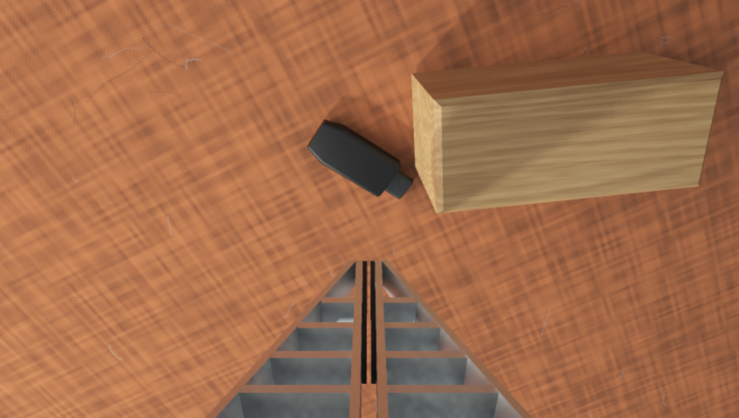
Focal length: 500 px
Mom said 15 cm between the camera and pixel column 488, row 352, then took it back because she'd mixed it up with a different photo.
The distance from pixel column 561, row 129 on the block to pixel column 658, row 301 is 11.5 cm.
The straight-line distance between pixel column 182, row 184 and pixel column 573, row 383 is 17.6 cm.
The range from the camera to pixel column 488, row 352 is 20.1 cm.
